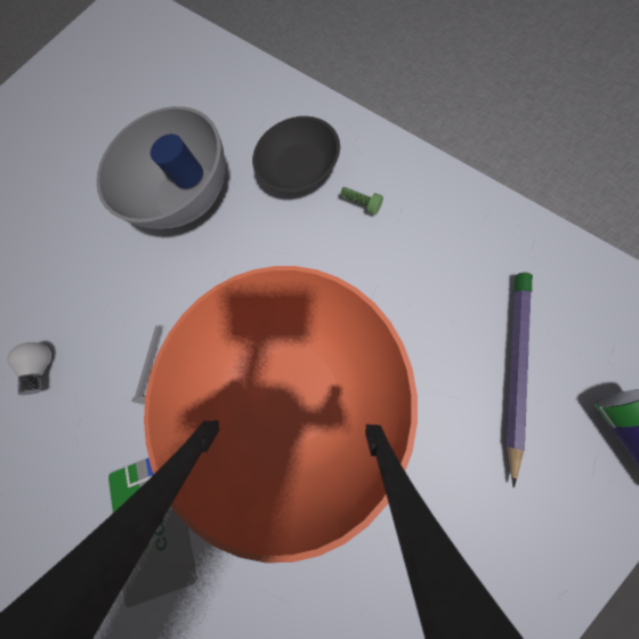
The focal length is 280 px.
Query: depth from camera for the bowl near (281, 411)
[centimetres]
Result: ~19.7 cm
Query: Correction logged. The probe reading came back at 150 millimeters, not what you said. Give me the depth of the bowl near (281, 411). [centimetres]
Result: 15 cm
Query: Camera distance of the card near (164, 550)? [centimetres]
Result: ~14.5 cm
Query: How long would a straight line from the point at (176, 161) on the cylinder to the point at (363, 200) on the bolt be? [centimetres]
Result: ~12 cm
